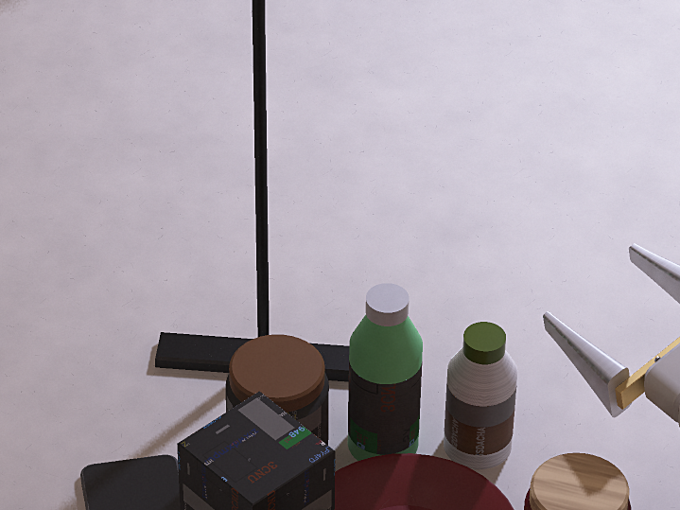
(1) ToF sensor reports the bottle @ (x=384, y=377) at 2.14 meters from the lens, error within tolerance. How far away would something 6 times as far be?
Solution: 12.84 meters
